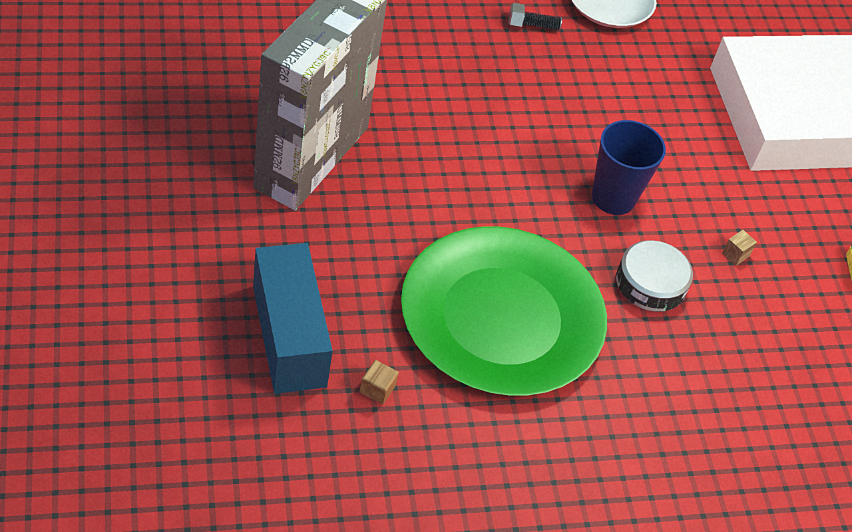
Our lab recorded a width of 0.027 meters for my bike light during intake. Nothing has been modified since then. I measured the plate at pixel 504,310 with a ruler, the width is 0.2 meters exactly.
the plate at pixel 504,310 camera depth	1.4 meters
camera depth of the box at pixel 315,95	1.3 meters
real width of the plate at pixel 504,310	0.2 meters
